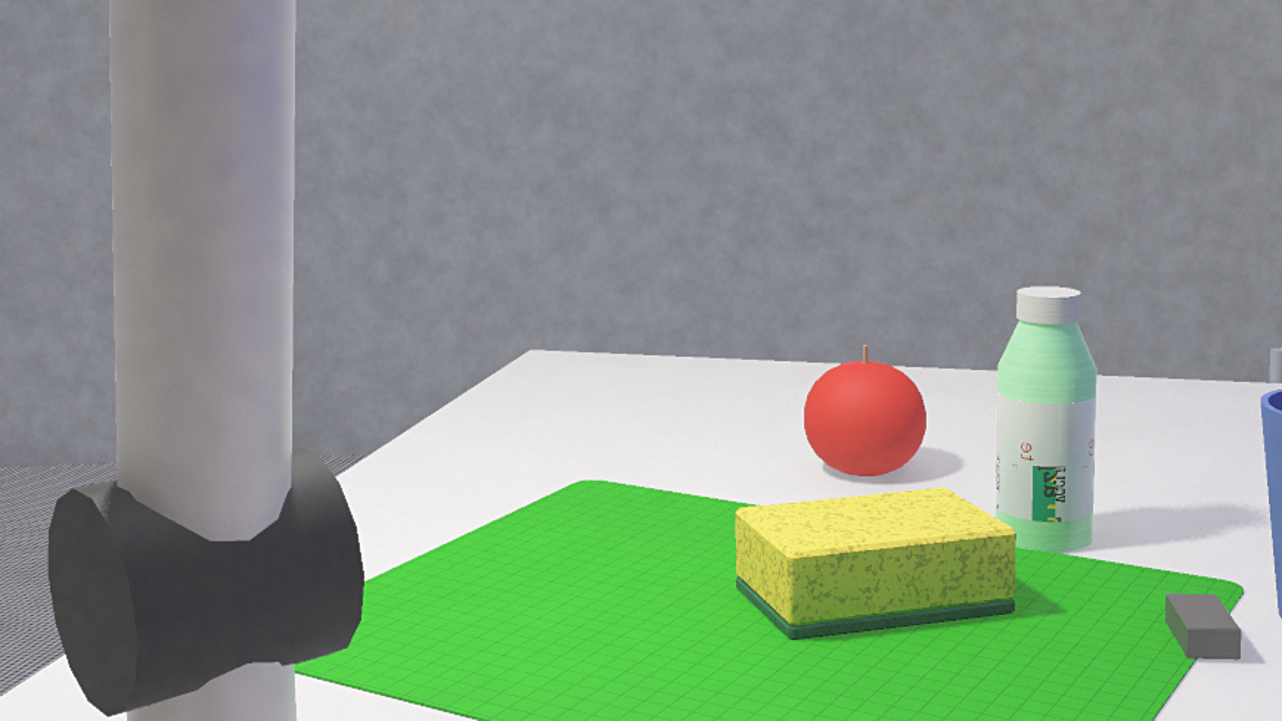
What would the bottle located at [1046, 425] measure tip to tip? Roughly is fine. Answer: 13 centimetres or so.
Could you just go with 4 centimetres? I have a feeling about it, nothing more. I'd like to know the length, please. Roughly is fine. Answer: My estimate is 13 centimetres.
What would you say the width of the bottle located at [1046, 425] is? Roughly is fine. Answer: 5 centimetres
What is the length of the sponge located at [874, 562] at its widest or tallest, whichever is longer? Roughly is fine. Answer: About 12 centimetres.
